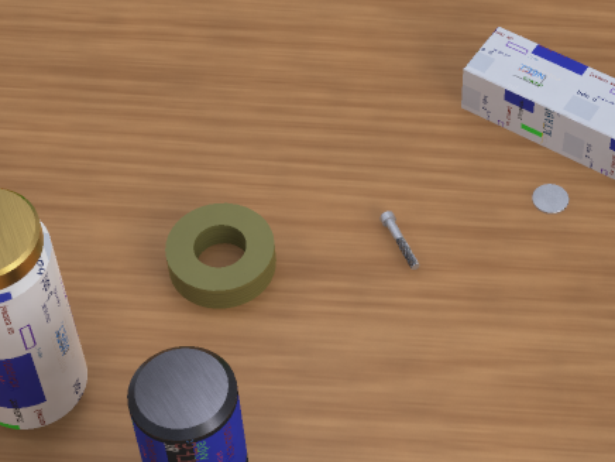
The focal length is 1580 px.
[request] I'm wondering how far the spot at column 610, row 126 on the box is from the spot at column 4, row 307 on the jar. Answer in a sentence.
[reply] Measured in 3D, the distance from the spot at column 4, row 307 on the jar to the spot at column 610, row 126 on the box is 39.5 cm.
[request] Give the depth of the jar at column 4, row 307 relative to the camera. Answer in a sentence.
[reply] The jar at column 4, row 307 is at a depth of 81.1 cm.
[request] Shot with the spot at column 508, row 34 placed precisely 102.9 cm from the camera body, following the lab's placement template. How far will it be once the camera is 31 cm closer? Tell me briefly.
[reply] That would be 71.9 cm.
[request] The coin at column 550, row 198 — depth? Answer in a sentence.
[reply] Along the camera's viewing axis, the coin at column 550, row 198 is 99.3 cm out.
